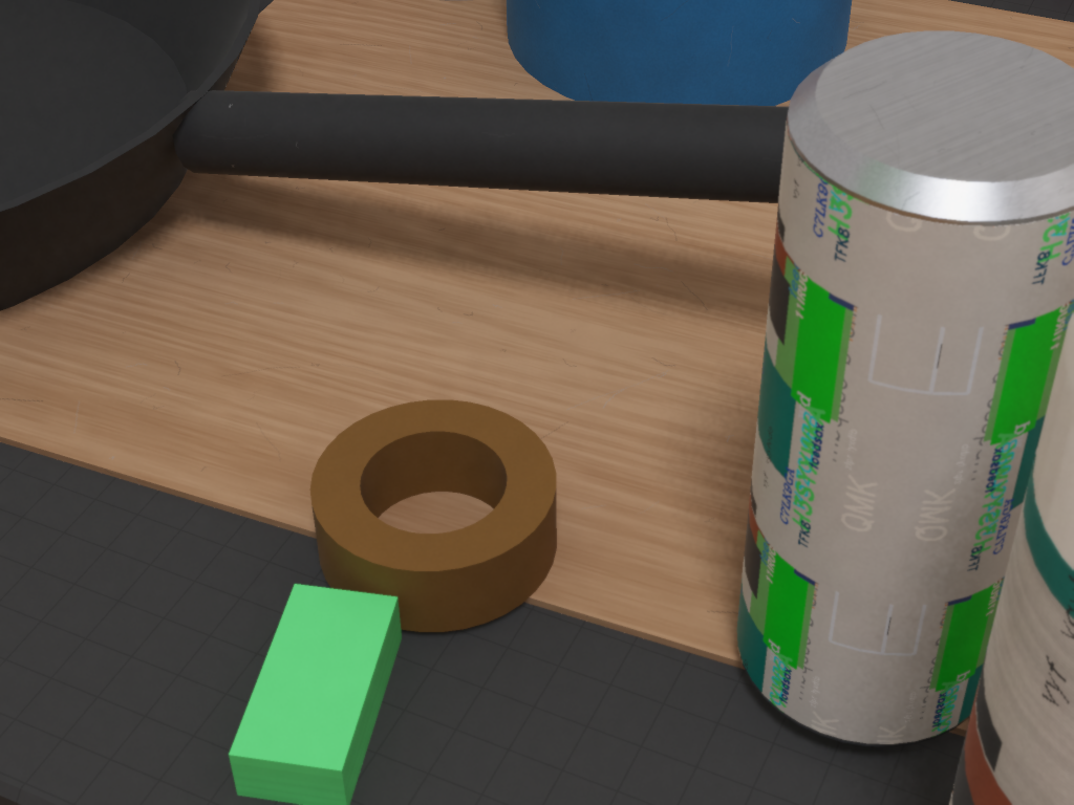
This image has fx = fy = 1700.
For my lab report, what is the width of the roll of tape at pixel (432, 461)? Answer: Approximately 2 inches.
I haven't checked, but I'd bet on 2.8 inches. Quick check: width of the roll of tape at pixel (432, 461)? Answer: It's about 2 inches across.
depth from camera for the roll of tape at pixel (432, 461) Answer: The roll of tape at pixel (432, 461) sits about 15.3 inches away.
